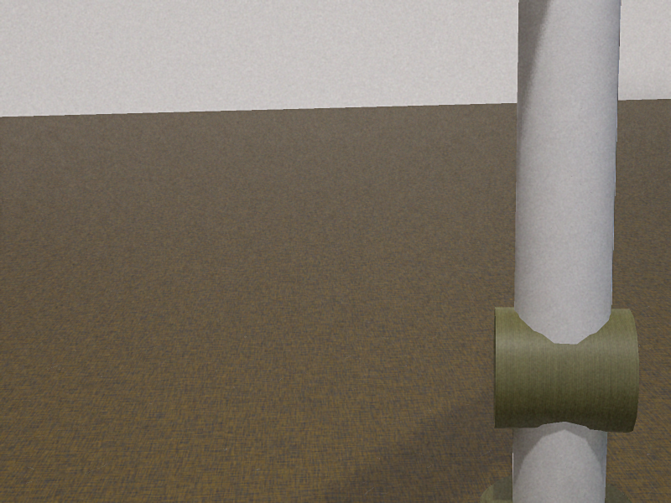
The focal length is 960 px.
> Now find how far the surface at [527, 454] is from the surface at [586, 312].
3.7 inches
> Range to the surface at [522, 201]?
21.5 inches
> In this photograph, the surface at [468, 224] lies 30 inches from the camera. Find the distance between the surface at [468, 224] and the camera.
30 inches
